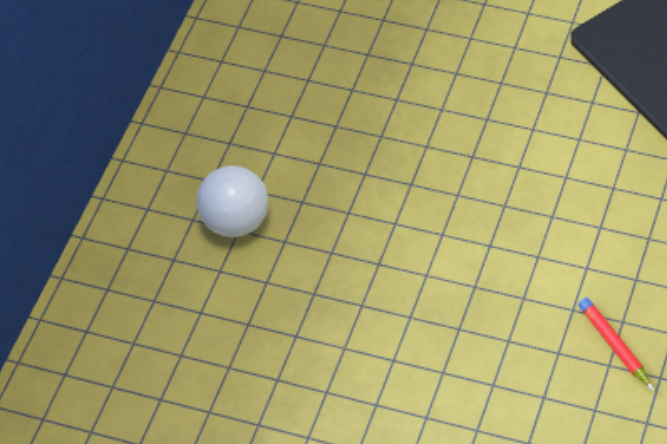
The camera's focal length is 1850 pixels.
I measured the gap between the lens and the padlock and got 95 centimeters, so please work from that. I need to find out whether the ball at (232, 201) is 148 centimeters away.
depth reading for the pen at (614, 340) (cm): 140
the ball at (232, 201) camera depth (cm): 146
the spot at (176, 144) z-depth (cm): 157
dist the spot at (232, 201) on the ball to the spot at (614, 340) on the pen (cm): 32
